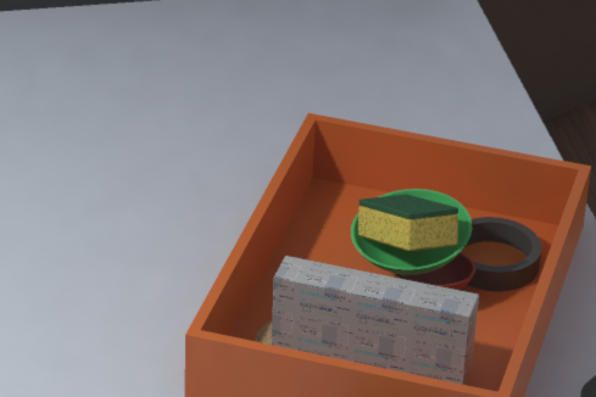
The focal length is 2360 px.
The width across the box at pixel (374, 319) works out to 0.09 m.
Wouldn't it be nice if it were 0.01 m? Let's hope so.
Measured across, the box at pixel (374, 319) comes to 0.09 m.
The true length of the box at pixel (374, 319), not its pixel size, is 0.19 m.
